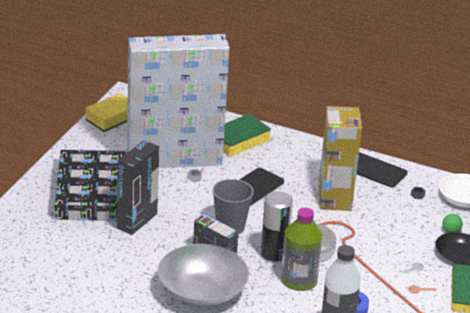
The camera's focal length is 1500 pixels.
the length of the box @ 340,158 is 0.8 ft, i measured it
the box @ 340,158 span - 0.8 ft.
